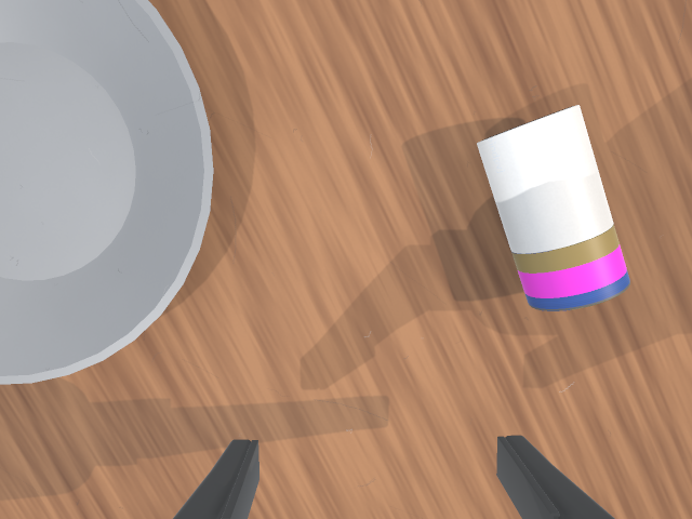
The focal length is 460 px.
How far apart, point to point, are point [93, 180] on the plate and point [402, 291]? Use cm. Straight line: 12.2 cm.
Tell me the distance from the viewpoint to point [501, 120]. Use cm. Somewhere near 16.8 cm.
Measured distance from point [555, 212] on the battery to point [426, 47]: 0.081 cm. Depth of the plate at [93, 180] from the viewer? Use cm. Somewhere near 16.6 cm.
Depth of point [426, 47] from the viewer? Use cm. I'd say 16.4 cm.
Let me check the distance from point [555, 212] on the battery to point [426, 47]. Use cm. It looks closer to 7.5 cm, so I'd double-check that 0.081 cm.
